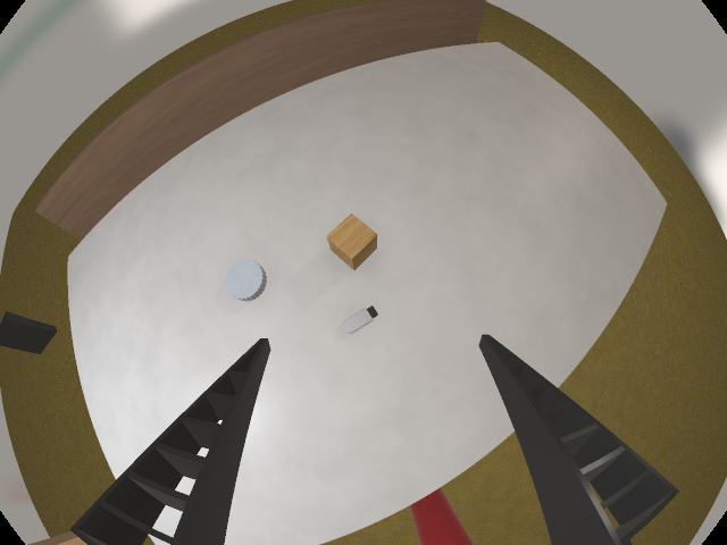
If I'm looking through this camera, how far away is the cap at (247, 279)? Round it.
34 centimetres
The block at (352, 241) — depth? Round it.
32 centimetres
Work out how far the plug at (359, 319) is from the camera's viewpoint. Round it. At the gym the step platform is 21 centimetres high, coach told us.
32 centimetres
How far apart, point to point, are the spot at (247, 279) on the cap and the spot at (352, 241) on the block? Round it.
15 centimetres
